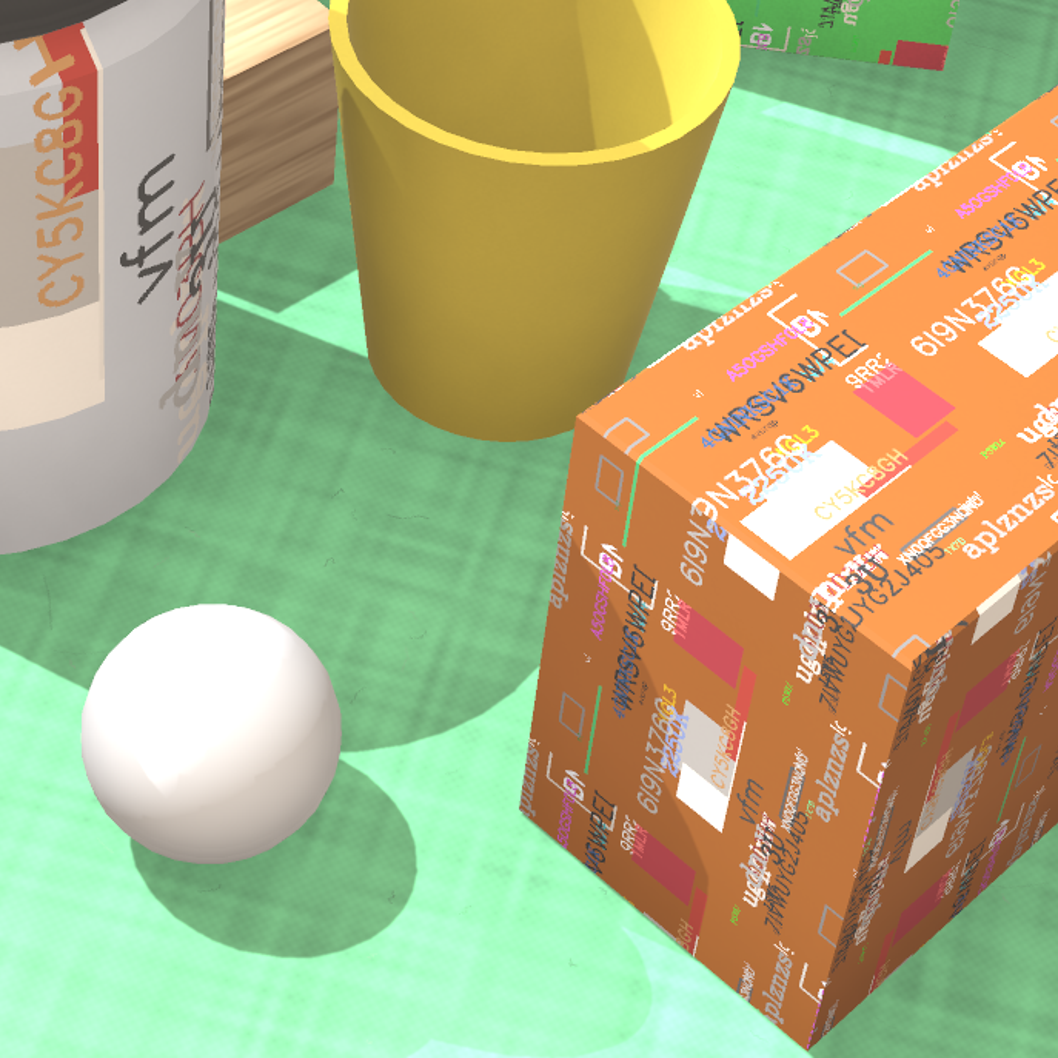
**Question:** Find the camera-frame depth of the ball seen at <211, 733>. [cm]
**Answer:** ~47.2 centimeters

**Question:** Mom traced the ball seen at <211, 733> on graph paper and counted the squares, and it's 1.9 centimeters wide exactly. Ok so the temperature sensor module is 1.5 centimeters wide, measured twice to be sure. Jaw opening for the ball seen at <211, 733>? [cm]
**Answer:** 1.9 centimeters

